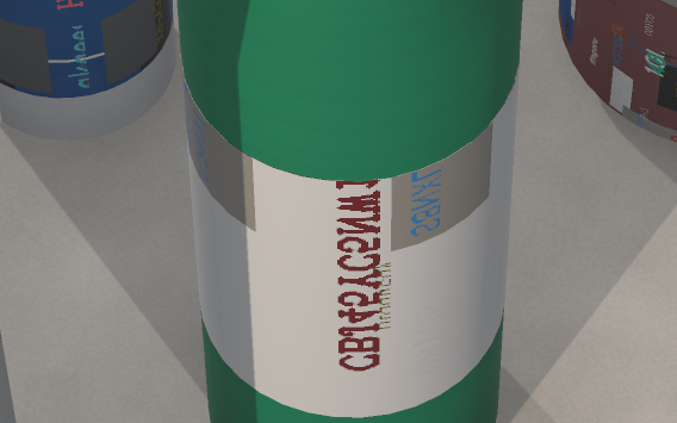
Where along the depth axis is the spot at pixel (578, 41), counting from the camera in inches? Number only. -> 26.9
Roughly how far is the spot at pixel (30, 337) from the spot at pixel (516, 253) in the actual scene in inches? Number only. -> 4.1
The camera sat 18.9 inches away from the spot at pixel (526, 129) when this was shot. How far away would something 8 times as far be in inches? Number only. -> 151.2
